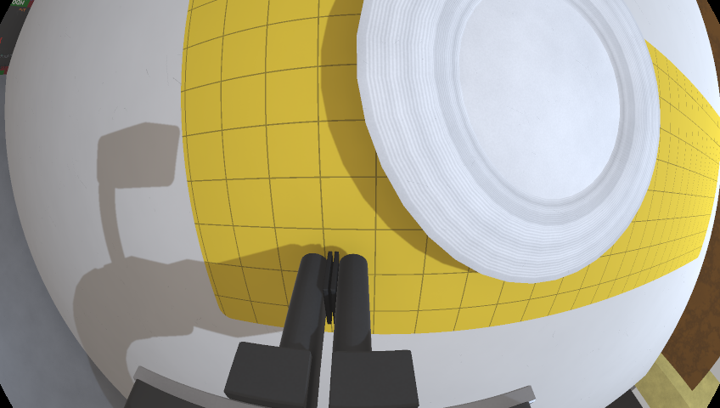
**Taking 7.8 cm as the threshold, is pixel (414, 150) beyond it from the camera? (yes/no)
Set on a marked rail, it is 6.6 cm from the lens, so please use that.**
No.

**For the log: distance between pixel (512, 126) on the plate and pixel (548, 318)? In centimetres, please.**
10 cm.

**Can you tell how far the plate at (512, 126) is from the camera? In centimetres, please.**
6.8 cm.

